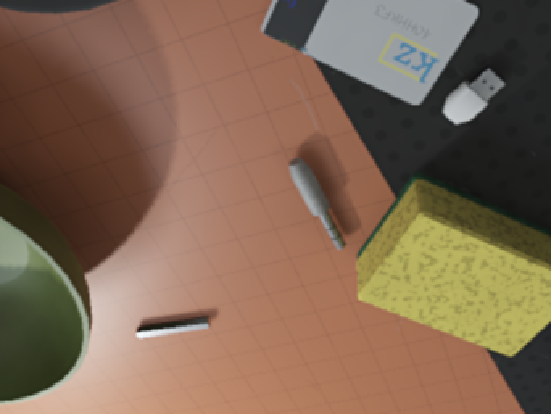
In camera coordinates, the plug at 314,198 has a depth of 34.8 cm.
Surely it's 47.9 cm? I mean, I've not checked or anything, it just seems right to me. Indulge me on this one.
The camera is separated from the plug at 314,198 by 34.8 cm.
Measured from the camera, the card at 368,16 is 29.6 cm away.
